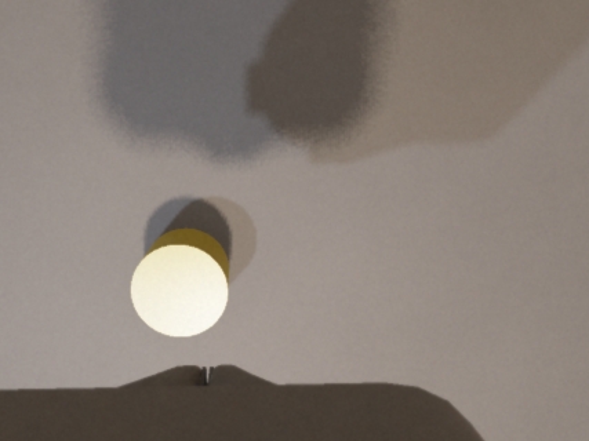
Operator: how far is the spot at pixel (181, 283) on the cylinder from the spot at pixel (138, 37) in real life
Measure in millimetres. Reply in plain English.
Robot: Straight-line distance, the spot at pixel (181, 283) on the cylinder to the spot at pixel (138, 37): 101 millimetres.
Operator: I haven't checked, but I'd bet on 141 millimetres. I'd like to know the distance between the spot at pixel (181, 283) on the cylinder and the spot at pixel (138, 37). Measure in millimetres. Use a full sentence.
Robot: Going straight from the spot at pixel (181, 283) on the cylinder to the spot at pixel (138, 37) covers 101 millimetres.
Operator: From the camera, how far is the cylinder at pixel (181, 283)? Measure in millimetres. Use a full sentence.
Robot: The camera depth at the cylinder at pixel (181, 283) is 218 millimetres.
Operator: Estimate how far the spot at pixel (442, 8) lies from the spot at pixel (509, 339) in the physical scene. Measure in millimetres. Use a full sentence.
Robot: A string stretched from the spot at pixel (509, 339) to the spot at pixel (442, 8) would measure 150 millimetres.
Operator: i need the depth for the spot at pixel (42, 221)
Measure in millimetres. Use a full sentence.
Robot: The camera depth at the spot at pixel (42, 221) is 239 millimetres.
